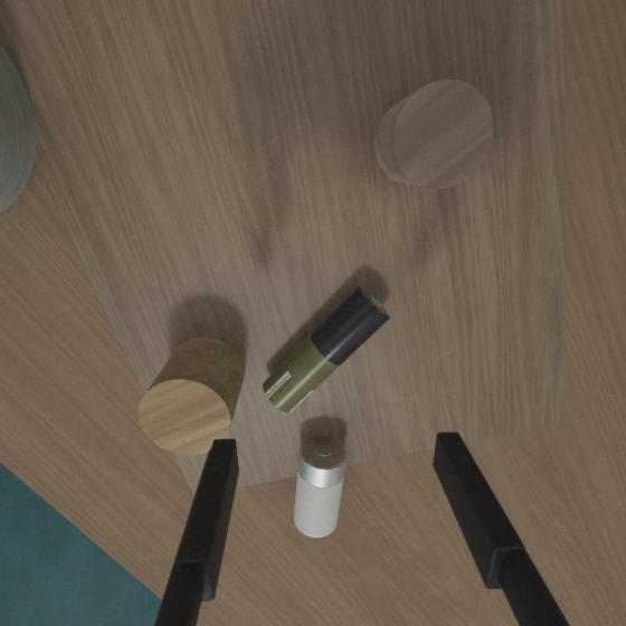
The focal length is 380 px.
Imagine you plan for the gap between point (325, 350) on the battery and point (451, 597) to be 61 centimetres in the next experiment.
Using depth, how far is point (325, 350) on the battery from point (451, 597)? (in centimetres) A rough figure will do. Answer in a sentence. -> It's about 23 centimetres.
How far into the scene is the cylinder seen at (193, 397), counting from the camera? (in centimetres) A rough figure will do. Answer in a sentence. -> The cylinder seen at (193, 397) sits about 16 centimetres away.
